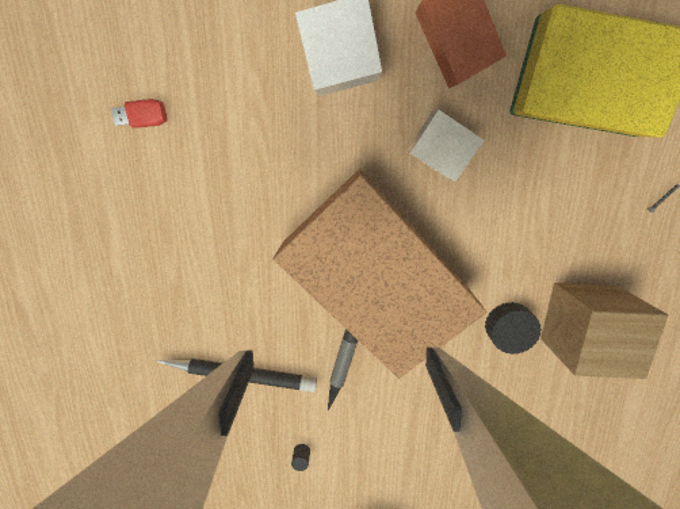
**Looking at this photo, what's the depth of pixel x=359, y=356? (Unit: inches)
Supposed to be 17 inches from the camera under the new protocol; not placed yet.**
roughly 13.2 inches

